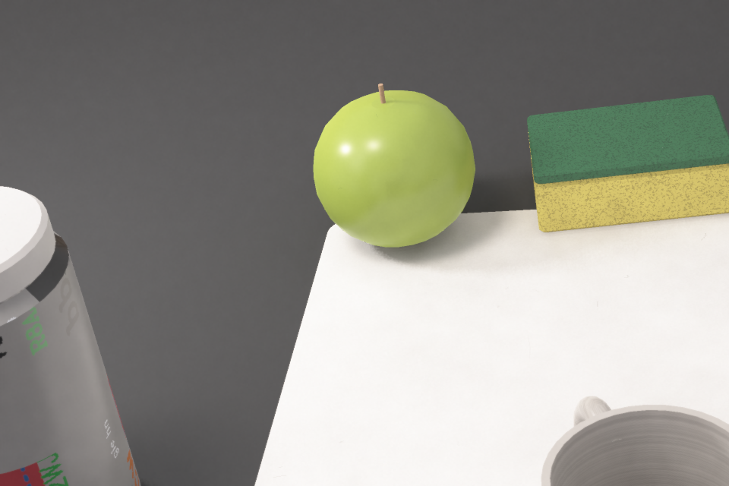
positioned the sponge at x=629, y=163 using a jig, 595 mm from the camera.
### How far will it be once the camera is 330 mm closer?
265 mm

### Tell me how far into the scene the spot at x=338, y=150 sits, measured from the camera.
592 mm

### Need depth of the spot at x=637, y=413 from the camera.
414 mm

